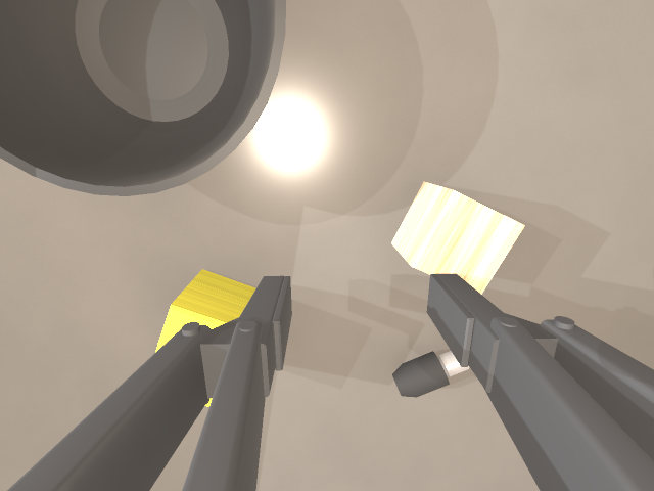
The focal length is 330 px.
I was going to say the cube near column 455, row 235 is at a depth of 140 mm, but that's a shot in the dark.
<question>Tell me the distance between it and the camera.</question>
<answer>roughly 125 mm</answer>
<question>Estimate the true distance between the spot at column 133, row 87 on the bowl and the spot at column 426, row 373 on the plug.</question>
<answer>roughly 182 mm</answer>
